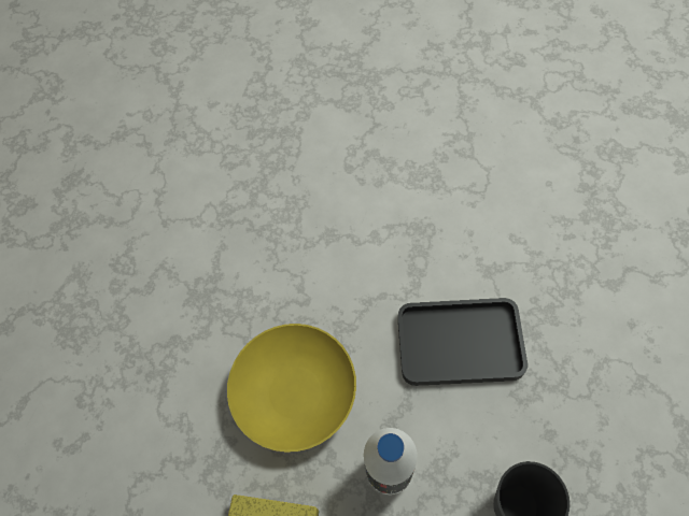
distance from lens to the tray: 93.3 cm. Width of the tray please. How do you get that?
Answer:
Depth ≈ 93.3 cm (as stated)
Edges: (460, 300), (464, 382)
Span in the image = sqrt((464 - 460)^2 + (382 - 300)^2) = 82 px
Focal length ≈ 630 px
Physical span = depth * span in the image / focal length = 93.3 * 82 / 630 = 12.1 cm
